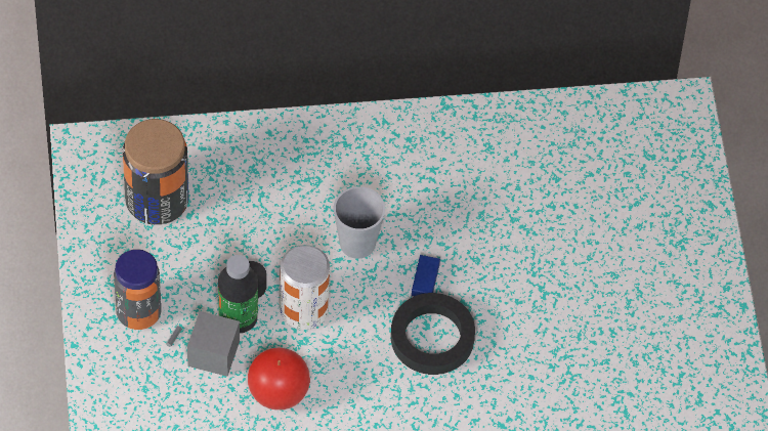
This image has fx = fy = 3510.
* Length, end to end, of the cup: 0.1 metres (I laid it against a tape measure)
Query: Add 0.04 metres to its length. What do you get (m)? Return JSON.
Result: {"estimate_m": 0.14}
